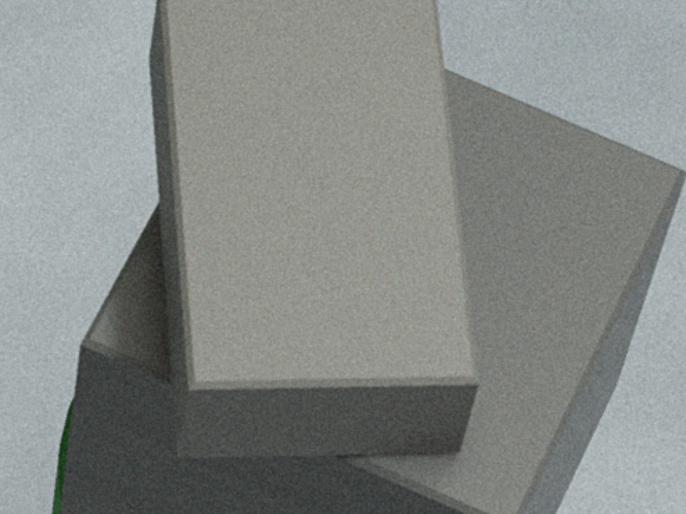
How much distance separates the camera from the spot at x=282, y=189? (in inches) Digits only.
15.1
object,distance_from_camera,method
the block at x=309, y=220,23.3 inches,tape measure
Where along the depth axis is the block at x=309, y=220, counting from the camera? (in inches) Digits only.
23.3
